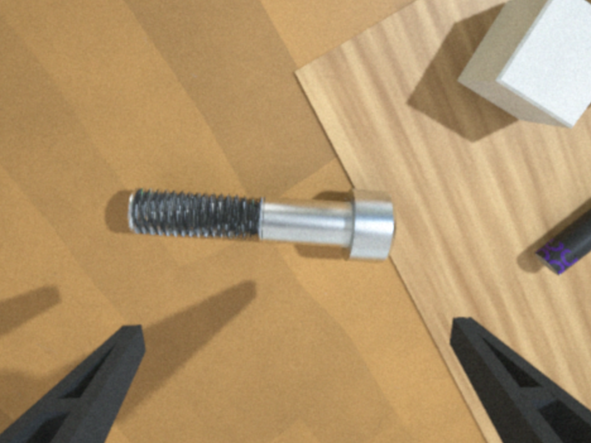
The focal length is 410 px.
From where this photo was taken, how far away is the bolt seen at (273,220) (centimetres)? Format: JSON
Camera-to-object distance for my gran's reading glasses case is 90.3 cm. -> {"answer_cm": 16.5}
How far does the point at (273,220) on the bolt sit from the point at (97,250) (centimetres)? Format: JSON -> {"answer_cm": 9}
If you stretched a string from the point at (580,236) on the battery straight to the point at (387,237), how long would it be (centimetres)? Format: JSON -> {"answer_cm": 9.4}
